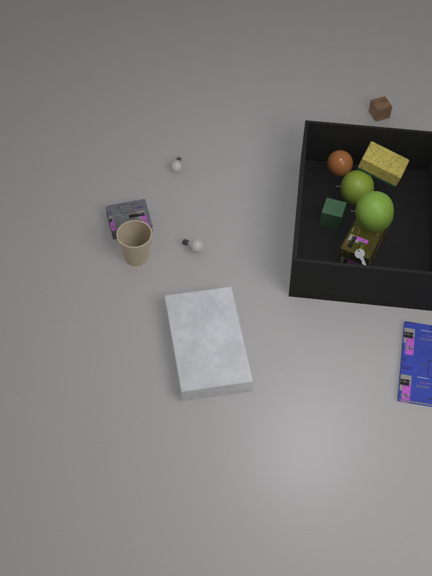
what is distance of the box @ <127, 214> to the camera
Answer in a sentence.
Along the camera's viewing axis, the box @ <127, 214> is 2.03 meters out.
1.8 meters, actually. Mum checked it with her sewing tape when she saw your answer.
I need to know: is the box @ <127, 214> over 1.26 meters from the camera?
yes
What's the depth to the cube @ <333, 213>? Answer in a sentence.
The cube @ <333, 213> sits 1.78 meters from the camera.
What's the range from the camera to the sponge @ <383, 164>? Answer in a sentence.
Seen from the camera, the sponge @ <383, 164> lies at a depth of 1.79 meters.
